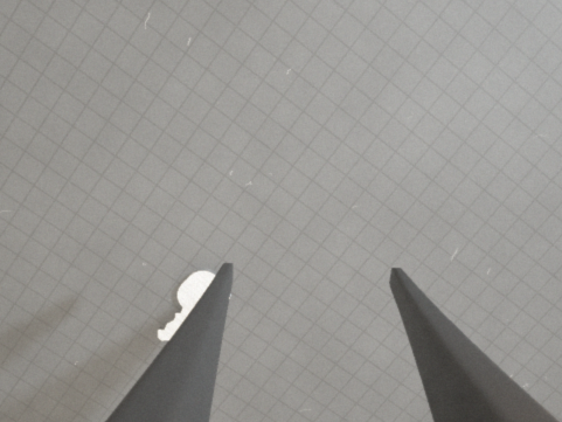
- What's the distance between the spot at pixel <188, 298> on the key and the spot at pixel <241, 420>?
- 6.7 centimetres
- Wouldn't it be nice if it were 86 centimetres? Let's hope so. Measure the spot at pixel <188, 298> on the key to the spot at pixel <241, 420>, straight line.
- 6.7 centimetres
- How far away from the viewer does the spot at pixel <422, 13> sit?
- 16.1 centimetres
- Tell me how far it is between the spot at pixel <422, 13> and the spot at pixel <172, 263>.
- 14.6 centimetres
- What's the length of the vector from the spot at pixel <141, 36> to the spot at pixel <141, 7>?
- 1.1 centimetres
